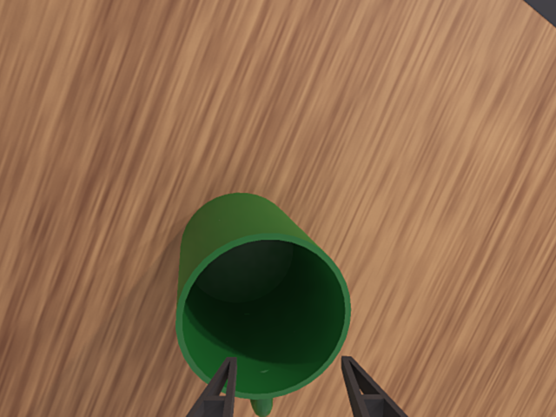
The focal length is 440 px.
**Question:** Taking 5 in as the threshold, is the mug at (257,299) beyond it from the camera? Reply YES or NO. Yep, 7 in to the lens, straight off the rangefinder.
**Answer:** YES

